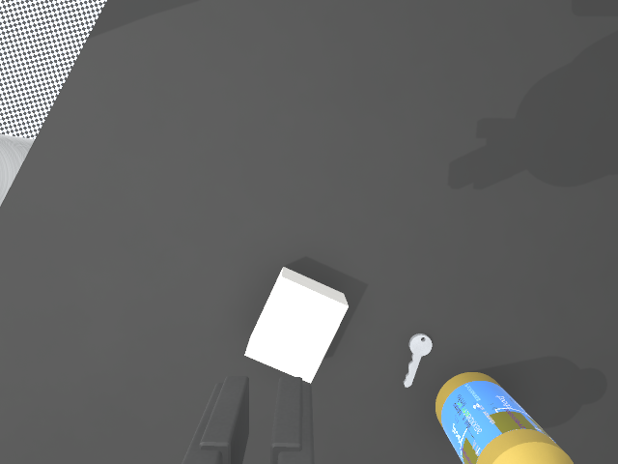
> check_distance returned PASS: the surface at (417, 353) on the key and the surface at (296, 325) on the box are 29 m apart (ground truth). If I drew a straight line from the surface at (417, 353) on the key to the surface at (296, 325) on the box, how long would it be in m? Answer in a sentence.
I think there's been a mix-up: it looks like 0.115 m, not 29 m.
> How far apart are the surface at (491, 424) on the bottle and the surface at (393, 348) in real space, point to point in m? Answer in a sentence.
It's about 0.091 m.
